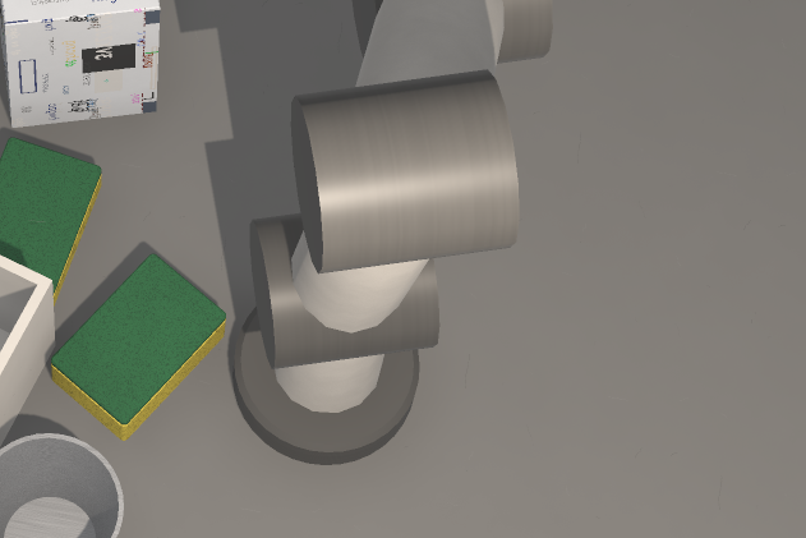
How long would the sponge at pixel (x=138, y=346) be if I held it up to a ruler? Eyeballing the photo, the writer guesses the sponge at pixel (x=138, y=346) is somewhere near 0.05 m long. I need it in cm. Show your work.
Distance from the camera ≈ 194.7 cm
Endpoints: (82, 406), (194, 287)
Apparent span = √((194 − 82)² + (406 − 287)²) = 163 px
Focal length ≈ 3120 px
Actual span = distance from the camera × apparent span ÷ focal length = 194.7 × 163 ÷ 3120 = 10.2 cm
